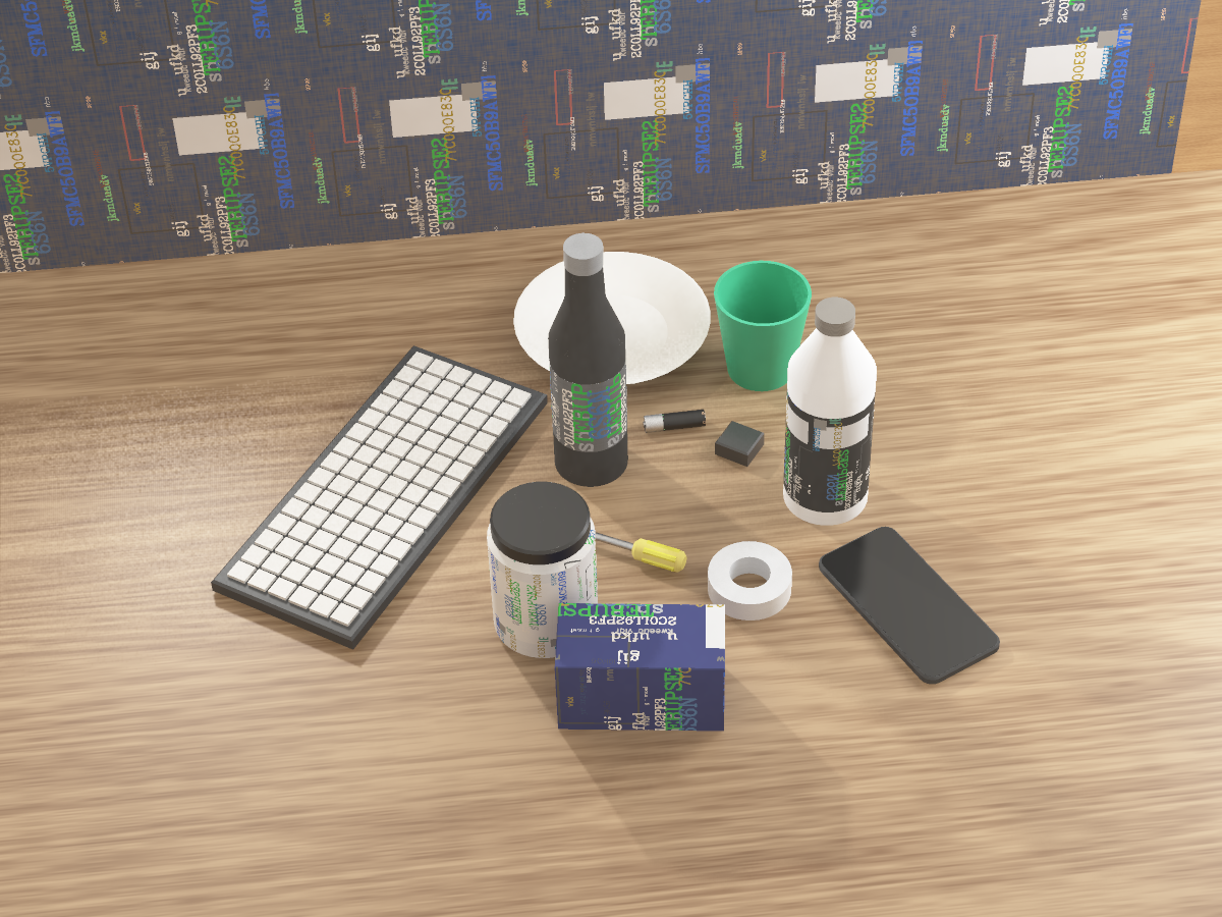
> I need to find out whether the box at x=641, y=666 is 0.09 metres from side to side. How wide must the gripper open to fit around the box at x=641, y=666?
The width of the box at x=641, y=666 is 0.12 metres.
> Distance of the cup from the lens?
The depth of the cup is 2.2 metres.
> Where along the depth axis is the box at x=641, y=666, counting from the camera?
The box at x=641, y=666 sits 1.88 metres from the camera.
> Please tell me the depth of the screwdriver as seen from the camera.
The scene depth at the screwdriver is 2.03 metres.
